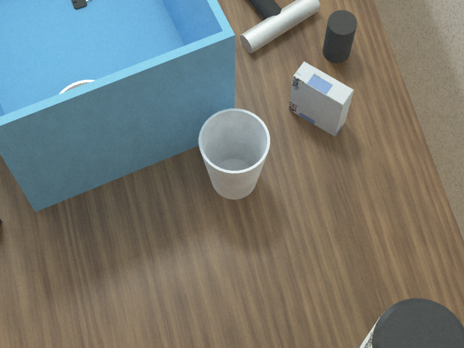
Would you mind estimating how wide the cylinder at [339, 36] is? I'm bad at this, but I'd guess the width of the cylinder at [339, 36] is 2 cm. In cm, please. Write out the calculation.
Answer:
Distance: about 105.6 cm
Endpoints: (325, 33), (352, 39)
Span in pixels = sqrt((352 - 325)^2 + (39 - 33)^2) = 28 px
Focal length: about 860 px
True span = distance * span in pixels / focal length = 105.6 * 28 / 860 = 3.4 cm
